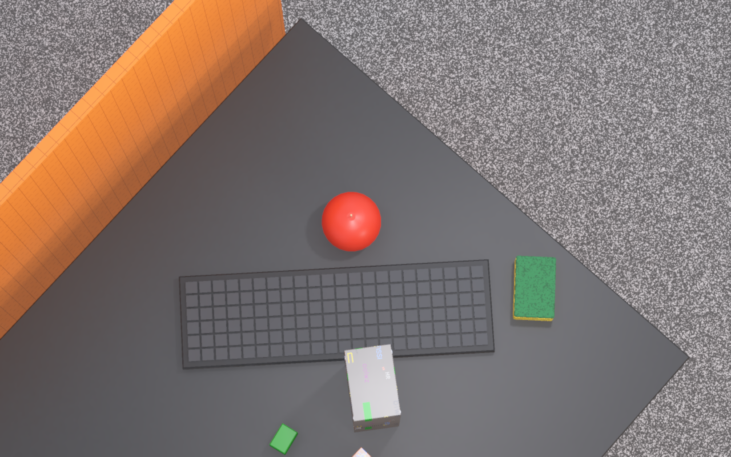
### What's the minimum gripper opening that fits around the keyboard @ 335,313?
My estimate is 0.13 m.

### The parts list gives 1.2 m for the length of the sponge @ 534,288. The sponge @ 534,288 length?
I think there's been a mix-up: it looks like 0.09 m, not 1.2 m.

